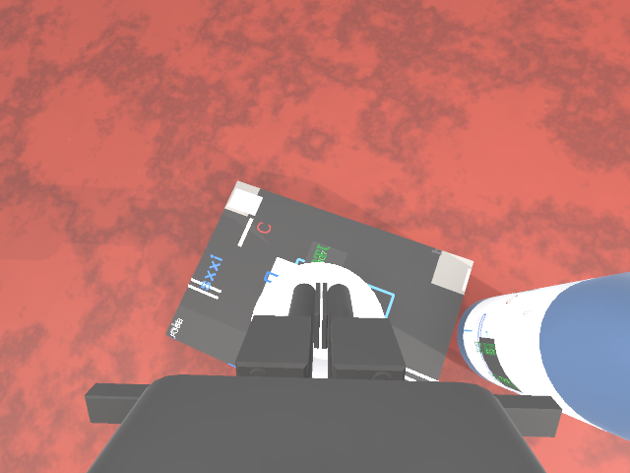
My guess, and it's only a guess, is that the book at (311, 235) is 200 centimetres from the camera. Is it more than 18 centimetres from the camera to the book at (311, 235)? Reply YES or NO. YES
